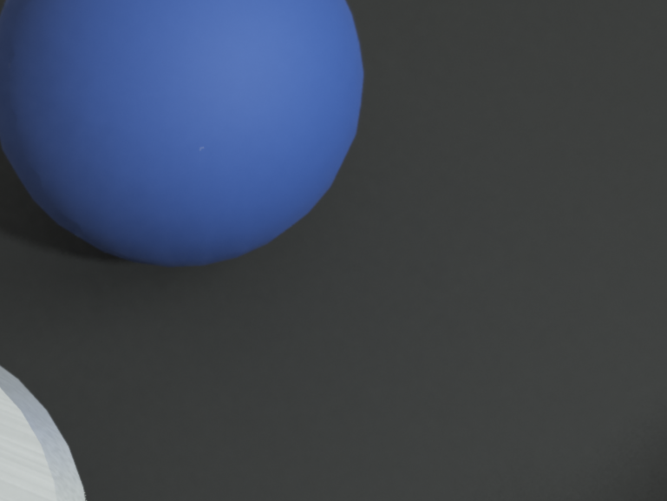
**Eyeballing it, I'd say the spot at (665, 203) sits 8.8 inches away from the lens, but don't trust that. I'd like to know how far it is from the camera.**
11.8 inches.

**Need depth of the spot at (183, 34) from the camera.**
9.3 inches.

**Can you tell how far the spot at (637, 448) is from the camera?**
10.5 inches.

